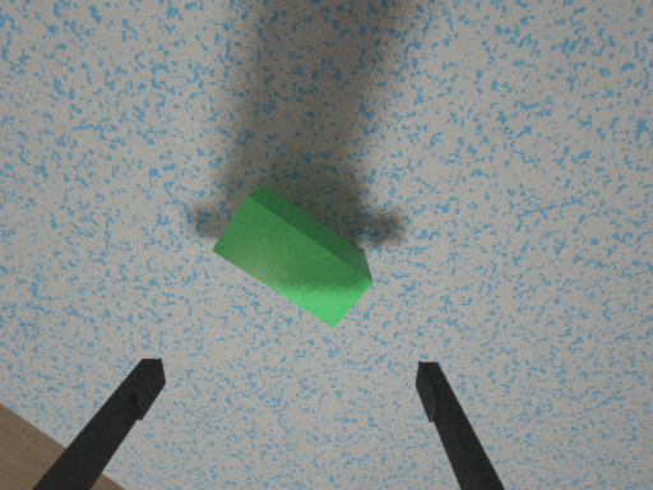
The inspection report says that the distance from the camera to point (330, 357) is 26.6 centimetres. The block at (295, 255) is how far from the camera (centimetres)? 18.3 centimetres
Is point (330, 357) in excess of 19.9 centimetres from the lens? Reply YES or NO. YES
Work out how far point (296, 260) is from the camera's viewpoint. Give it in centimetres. 18.4 centimetres
